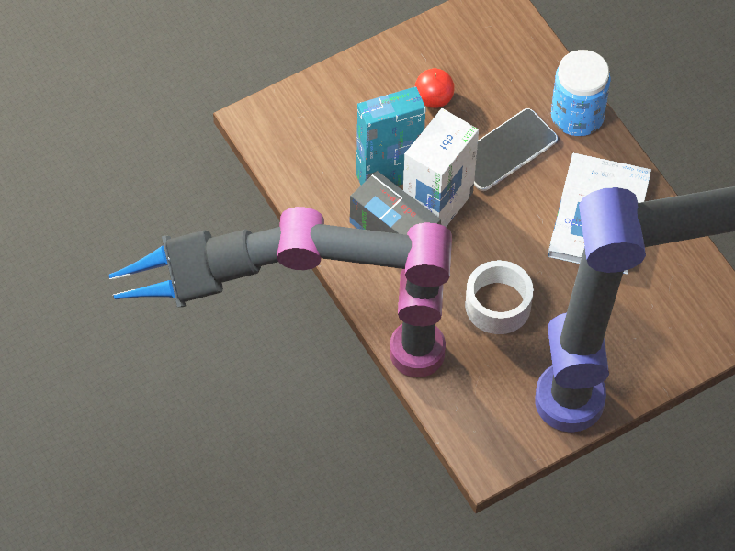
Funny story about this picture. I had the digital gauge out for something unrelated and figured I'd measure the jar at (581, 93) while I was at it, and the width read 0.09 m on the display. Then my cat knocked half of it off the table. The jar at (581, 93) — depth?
The depth is 4.58 m.
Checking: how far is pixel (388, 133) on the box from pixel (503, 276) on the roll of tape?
0.31 m
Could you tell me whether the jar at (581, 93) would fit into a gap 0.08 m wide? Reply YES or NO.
NO
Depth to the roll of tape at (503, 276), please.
The camera is 4.53 m from the roll of tape at (503, 276).
